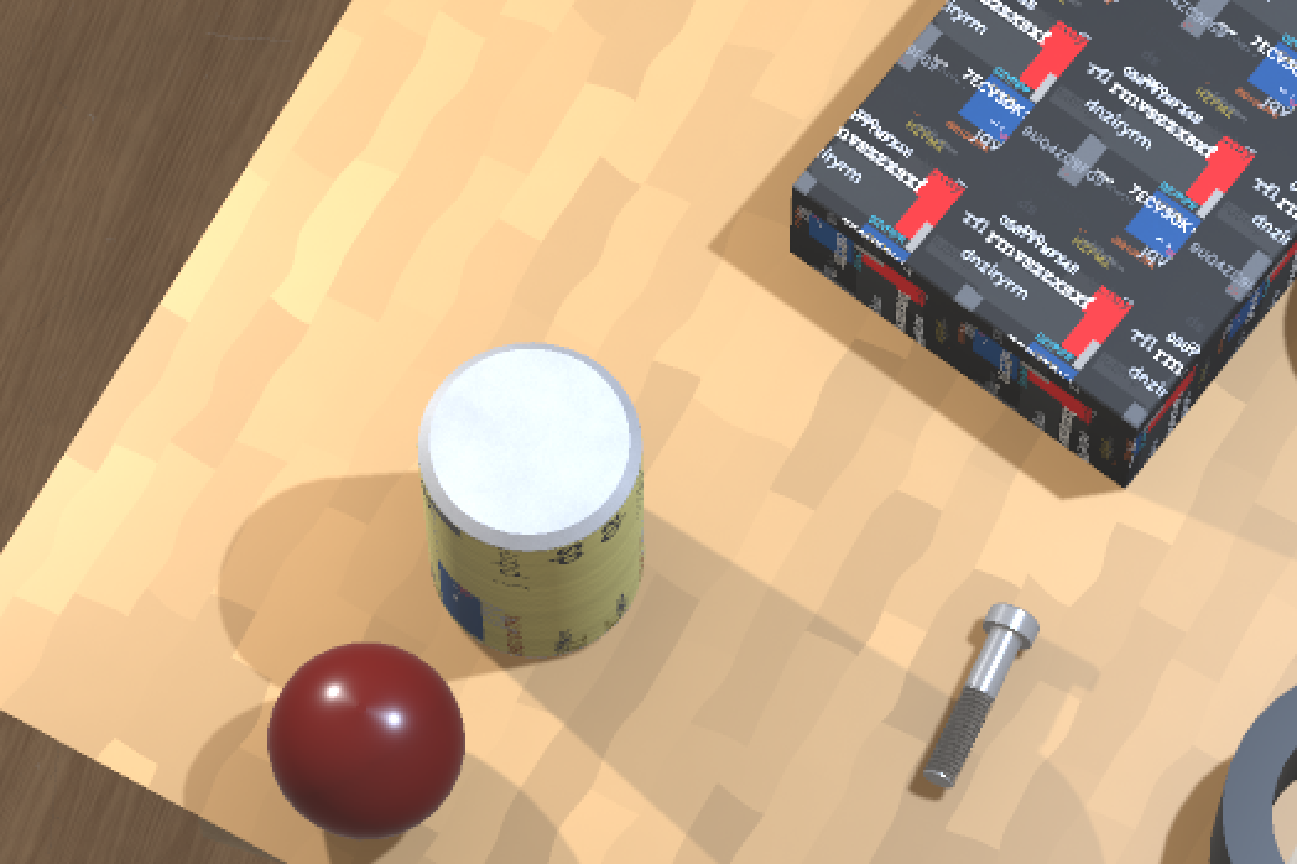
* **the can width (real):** 0.07 m
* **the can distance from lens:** 1.87 m
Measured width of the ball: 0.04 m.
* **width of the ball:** 0.04 m
